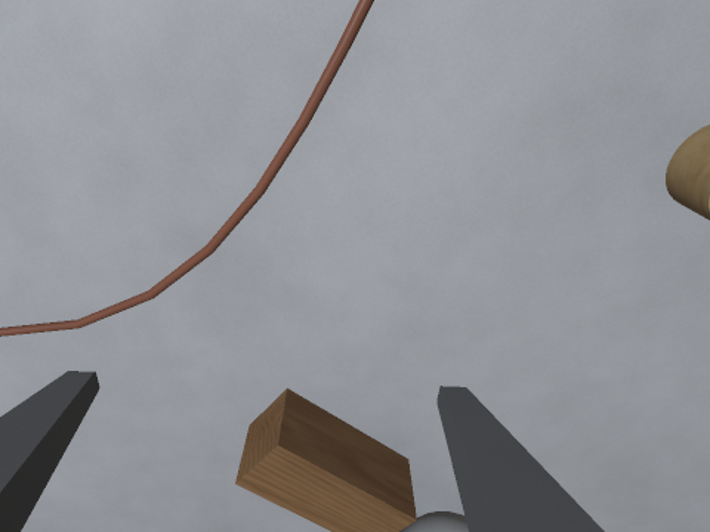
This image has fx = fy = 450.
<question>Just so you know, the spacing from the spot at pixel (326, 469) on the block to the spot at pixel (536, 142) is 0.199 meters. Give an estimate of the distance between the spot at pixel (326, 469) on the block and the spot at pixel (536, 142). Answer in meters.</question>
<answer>0.199 meters</answer>
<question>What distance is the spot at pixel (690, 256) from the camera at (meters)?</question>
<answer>roughly 0.233 meters</answer>
